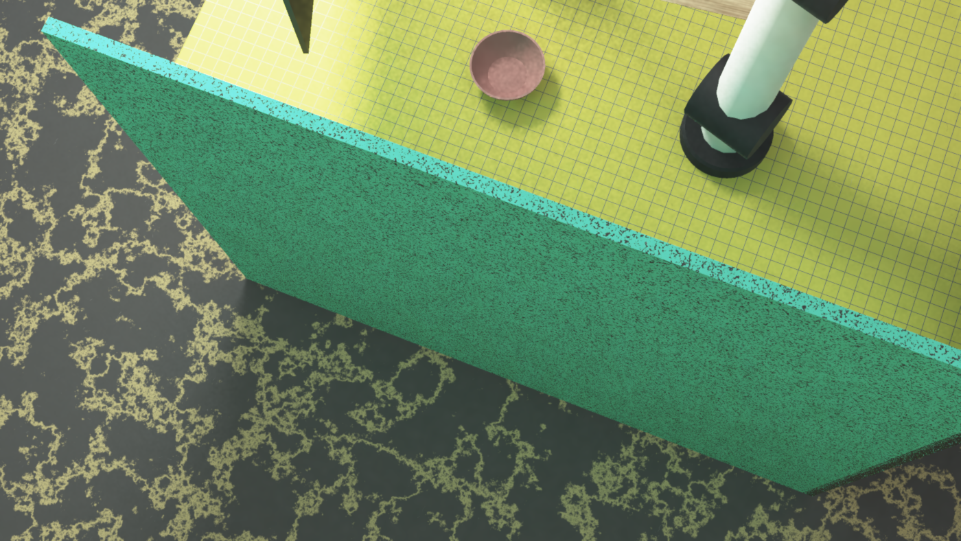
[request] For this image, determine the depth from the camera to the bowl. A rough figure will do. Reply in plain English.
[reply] The bowl sits 1.9 m from the camera.
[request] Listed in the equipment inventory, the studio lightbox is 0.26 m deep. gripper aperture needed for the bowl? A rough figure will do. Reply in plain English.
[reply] The span of the bowl from edge to edge is 0.1 m.
